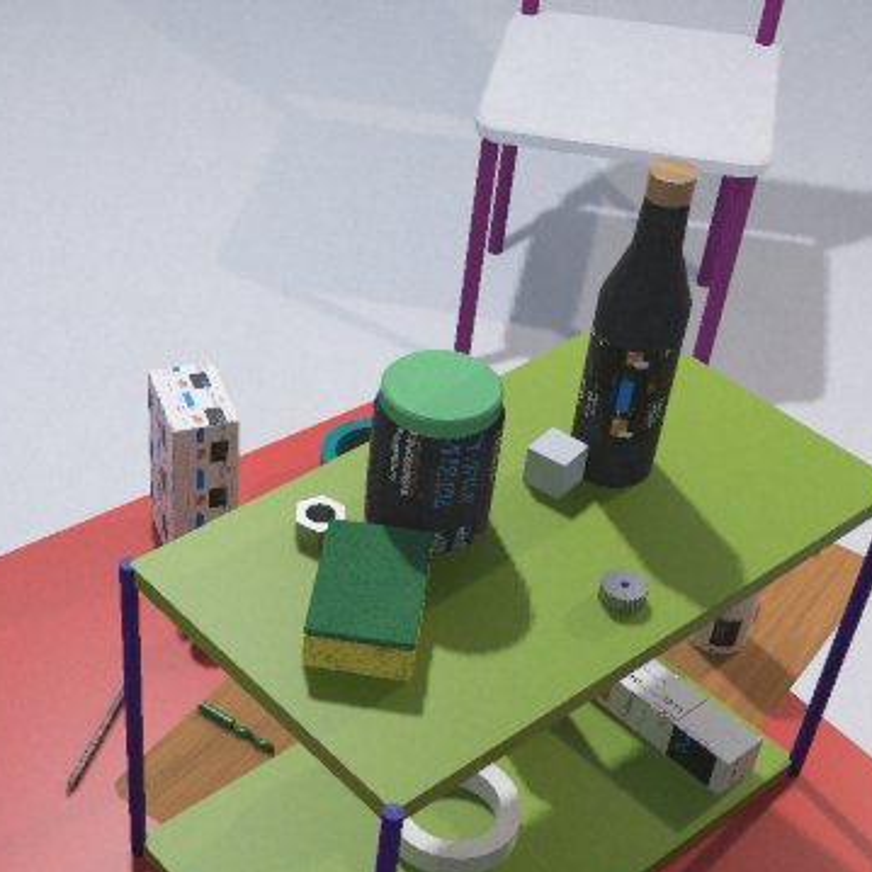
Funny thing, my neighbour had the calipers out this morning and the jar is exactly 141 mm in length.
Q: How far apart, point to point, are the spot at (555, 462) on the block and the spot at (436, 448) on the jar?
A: About 161 mm.
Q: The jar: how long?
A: 141 mm.
